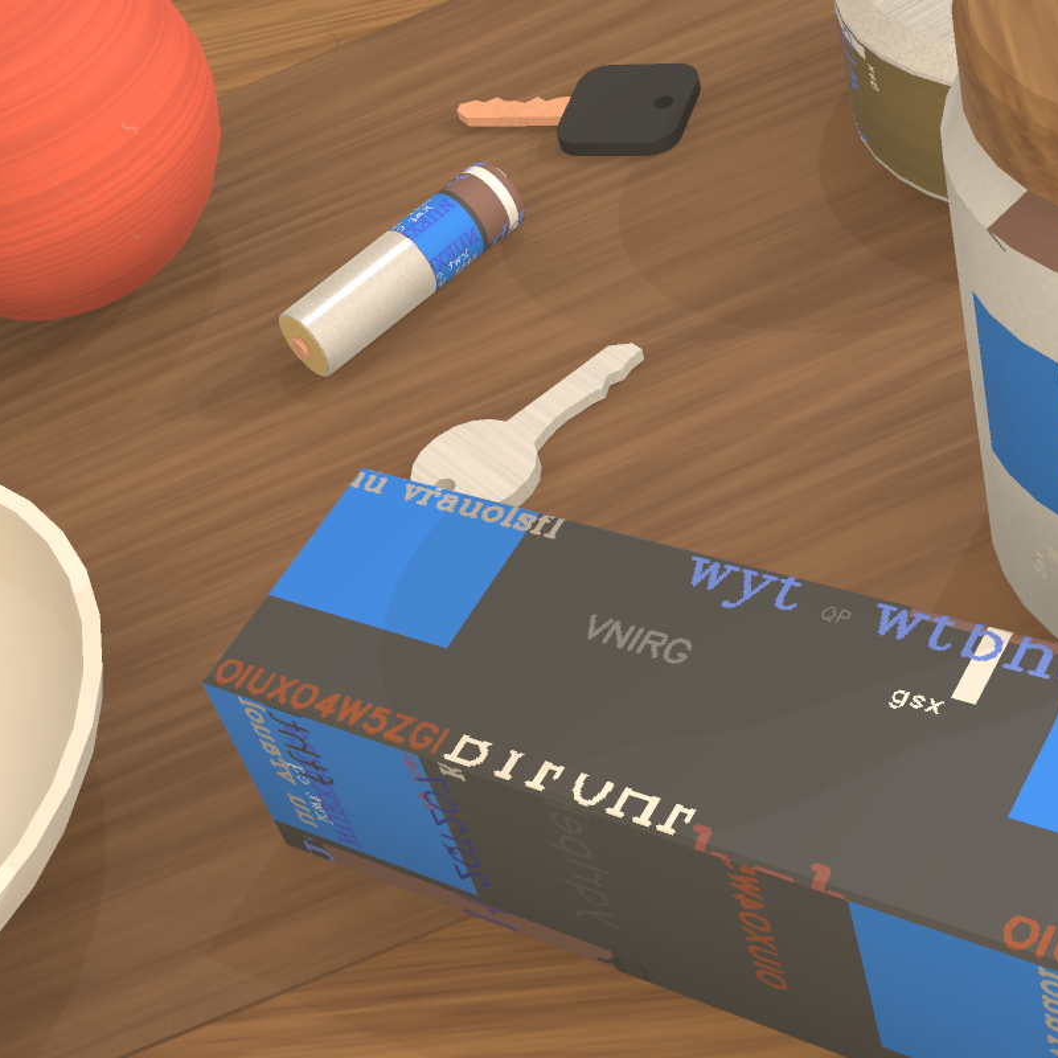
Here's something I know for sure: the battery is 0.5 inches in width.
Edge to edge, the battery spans 0.5 inches.
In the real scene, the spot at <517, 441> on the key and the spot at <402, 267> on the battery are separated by 1.7 inches, point to point.
